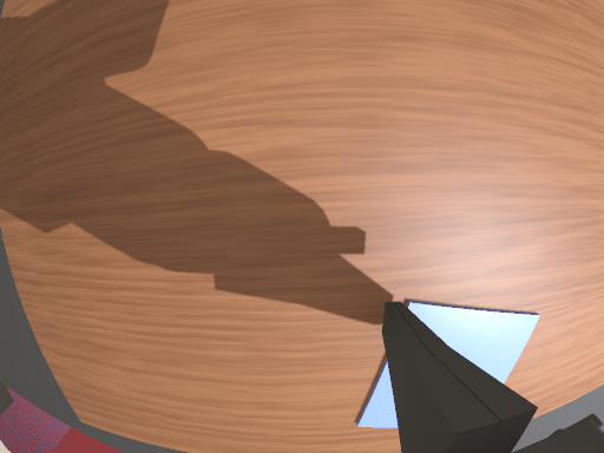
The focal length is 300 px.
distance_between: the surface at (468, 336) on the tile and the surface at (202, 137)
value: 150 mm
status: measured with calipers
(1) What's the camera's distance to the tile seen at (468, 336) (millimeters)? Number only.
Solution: 122
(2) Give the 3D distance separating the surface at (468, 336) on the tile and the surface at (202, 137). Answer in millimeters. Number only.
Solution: 150
